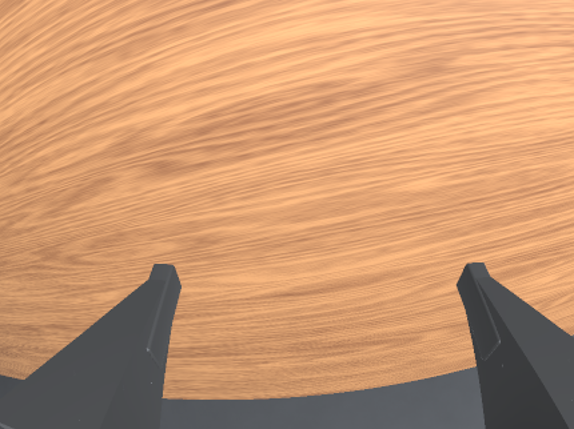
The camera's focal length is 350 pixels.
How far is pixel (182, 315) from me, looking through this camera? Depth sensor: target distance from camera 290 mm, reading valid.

290 mm

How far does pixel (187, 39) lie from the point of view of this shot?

150 mm

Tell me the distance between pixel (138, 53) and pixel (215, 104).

49 mm

